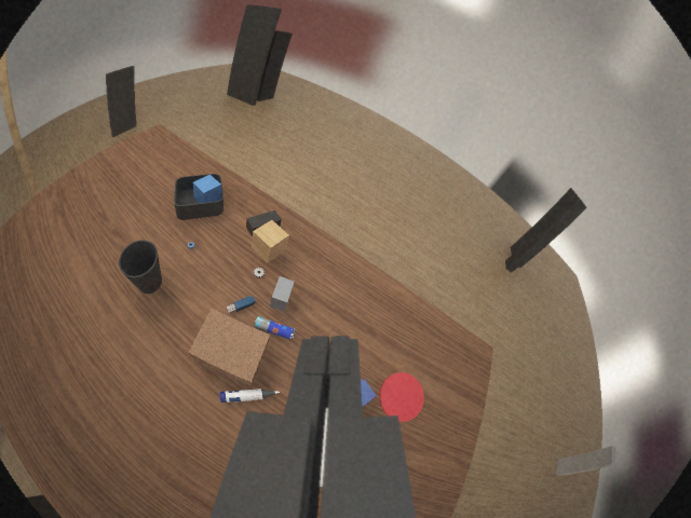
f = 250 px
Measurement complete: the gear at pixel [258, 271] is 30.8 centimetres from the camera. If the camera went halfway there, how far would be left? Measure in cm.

15.4

